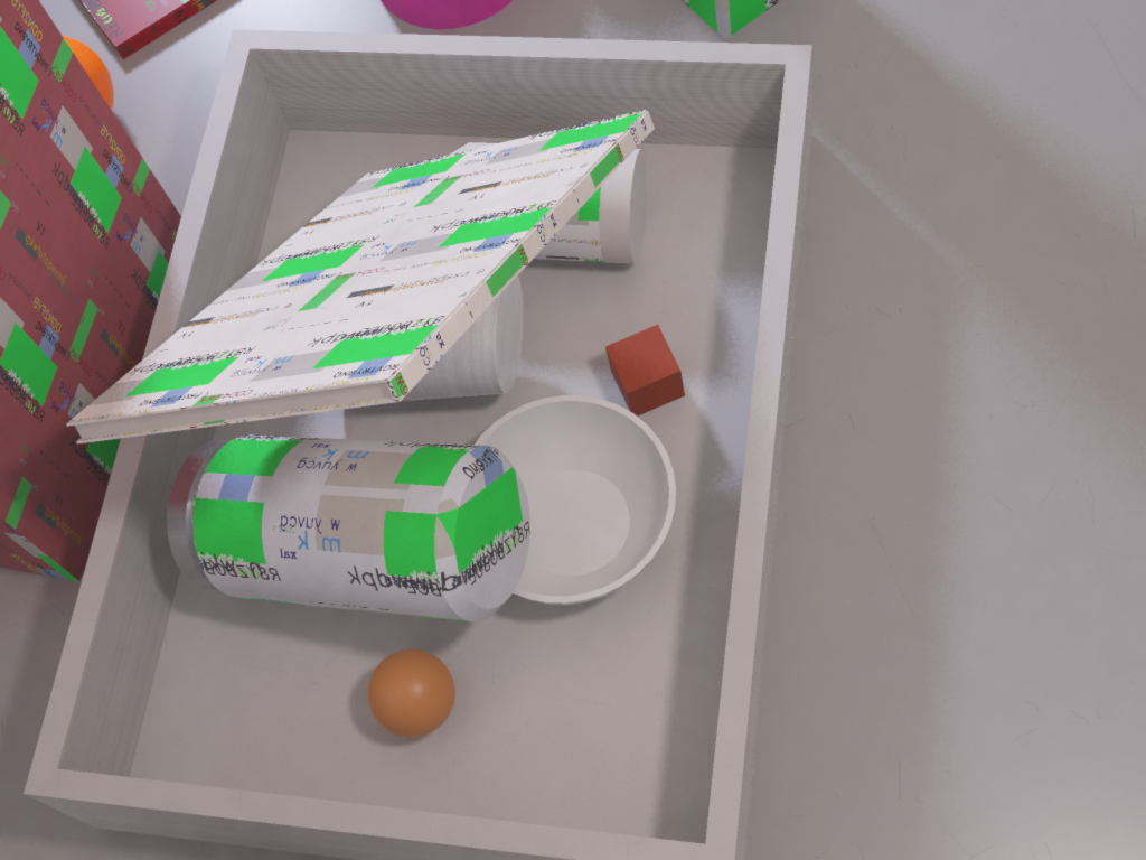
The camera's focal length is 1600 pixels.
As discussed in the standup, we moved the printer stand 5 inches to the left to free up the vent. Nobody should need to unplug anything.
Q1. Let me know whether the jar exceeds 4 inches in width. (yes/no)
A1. No.

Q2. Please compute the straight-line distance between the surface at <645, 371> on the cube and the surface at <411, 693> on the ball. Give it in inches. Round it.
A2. 7 inches.

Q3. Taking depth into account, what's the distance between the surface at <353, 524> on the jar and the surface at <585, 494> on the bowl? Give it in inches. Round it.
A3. 6 inches.

